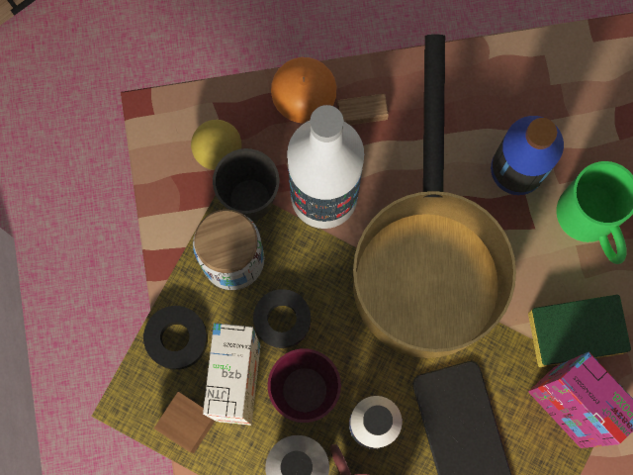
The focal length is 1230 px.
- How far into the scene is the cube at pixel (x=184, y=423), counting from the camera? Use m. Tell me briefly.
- It's 1.307 m away.
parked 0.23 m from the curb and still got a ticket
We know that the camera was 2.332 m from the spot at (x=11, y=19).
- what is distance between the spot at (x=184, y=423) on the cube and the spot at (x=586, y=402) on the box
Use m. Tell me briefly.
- 0.446 m
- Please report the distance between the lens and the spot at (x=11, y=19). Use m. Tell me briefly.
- 2.332 m, going by the figure you gave.
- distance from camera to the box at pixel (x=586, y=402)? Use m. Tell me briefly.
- It's 1.26 m away.
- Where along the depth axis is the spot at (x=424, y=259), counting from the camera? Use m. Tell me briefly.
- The depth is 1.474 m.
